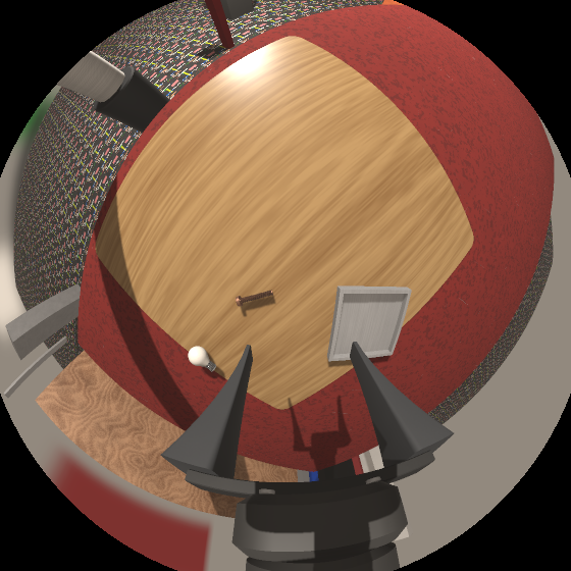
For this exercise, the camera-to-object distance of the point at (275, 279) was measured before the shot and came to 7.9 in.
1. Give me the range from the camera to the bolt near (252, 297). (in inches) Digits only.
7.8
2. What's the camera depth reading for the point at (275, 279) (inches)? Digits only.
7.9
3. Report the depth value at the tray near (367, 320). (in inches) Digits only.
8.5
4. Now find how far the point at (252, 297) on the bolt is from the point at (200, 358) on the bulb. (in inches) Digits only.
4.2
